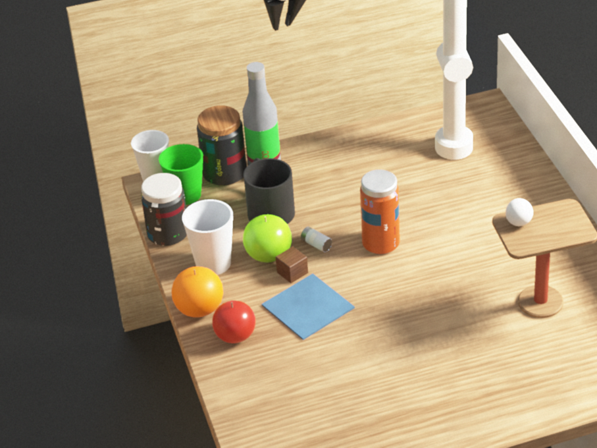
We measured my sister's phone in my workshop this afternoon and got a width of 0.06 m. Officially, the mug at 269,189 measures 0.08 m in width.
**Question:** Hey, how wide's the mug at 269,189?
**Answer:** 0.08 m.

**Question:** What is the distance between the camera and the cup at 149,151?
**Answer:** 2.77 m.

